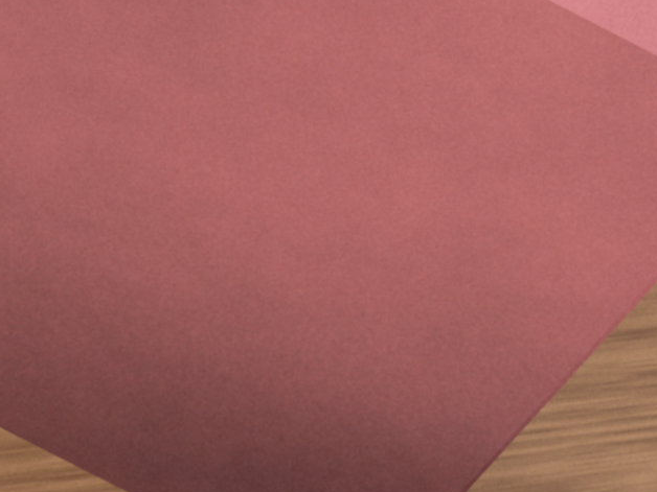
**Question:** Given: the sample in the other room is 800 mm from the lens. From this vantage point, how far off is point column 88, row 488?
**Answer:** 573 mm

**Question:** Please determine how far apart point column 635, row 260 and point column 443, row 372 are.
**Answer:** 74 mm

